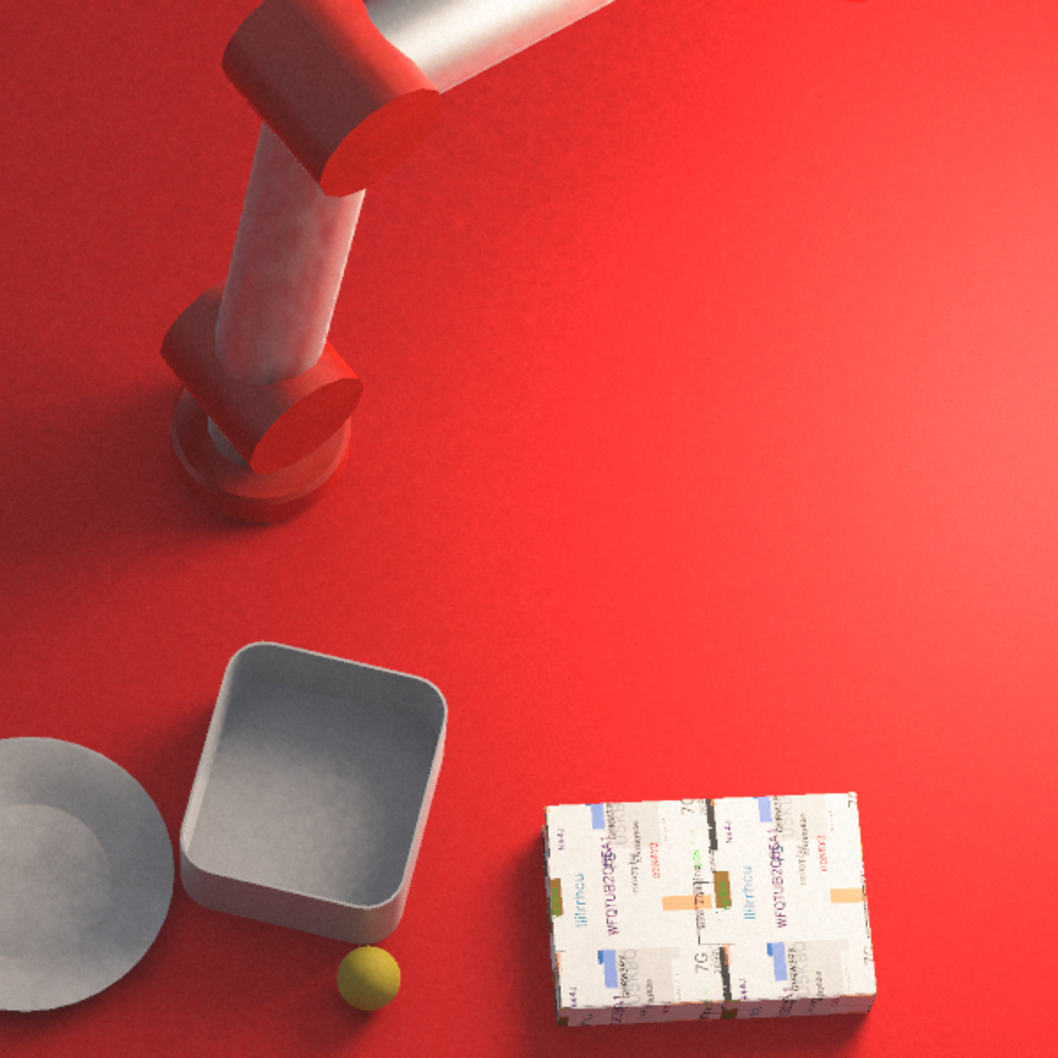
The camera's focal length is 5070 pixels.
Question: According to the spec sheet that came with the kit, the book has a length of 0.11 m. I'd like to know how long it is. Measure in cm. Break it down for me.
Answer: True size = 11.0 cm (from the question)
Answer: 11.0 cm
